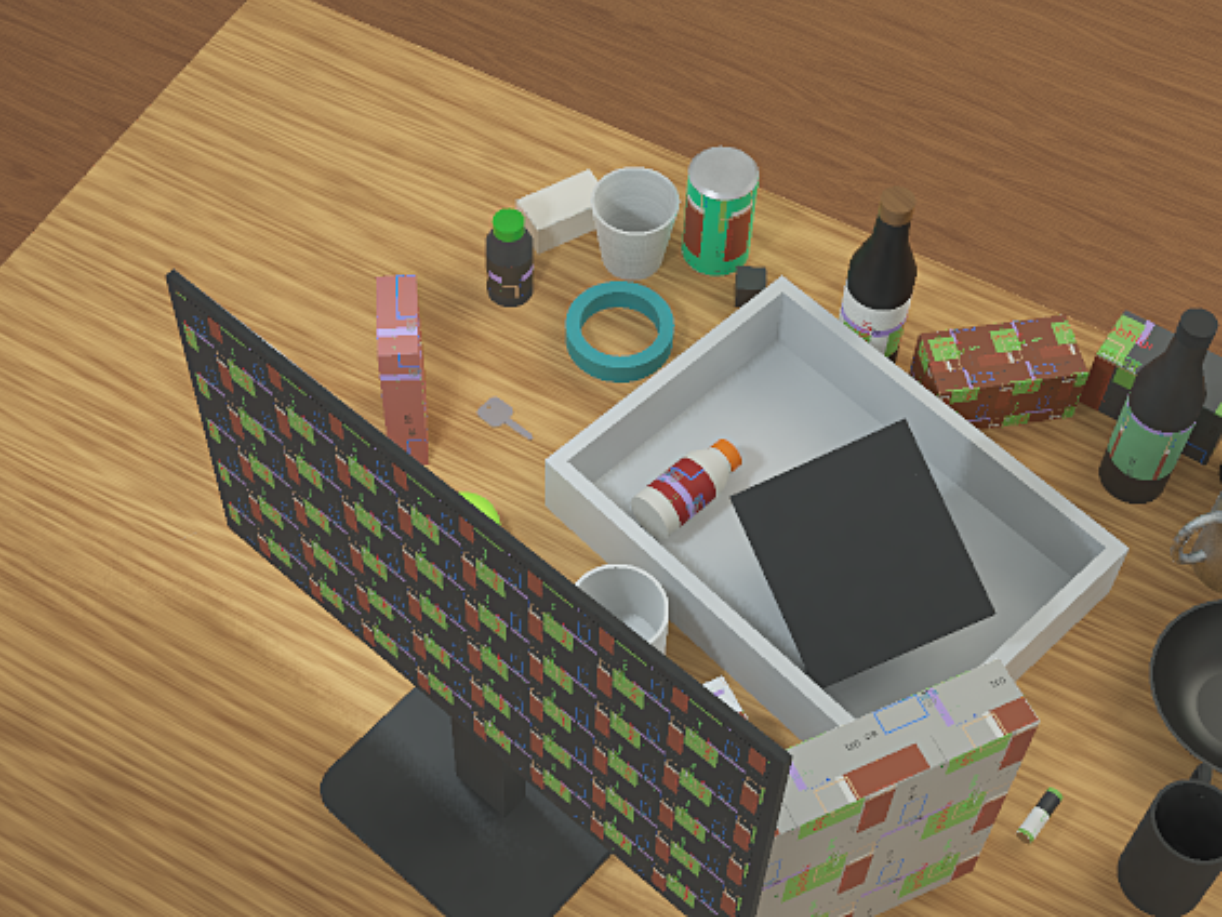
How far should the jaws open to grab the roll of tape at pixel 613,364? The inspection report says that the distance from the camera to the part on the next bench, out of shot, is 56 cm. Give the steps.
Depth ≈ 189.4 cm
Opposite edges: (565, 331), (673, 331)
Size in the image = 673 - 565 = 108 px
Focal length ≈ 2010 px
True size = depth × size in the image / focal length = 189.4 × 108 / 2010 = 10.2 cm
